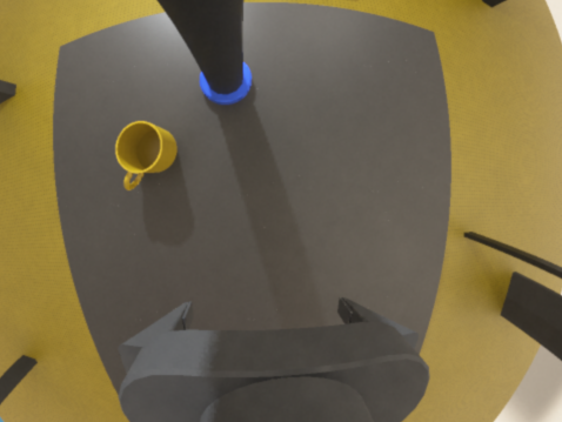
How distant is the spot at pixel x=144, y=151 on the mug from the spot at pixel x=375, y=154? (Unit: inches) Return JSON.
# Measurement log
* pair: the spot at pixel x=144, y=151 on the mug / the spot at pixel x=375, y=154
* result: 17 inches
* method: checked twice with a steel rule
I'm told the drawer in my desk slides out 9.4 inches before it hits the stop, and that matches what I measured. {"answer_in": 17}
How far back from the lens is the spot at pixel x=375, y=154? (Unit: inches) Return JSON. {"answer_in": 18.3}
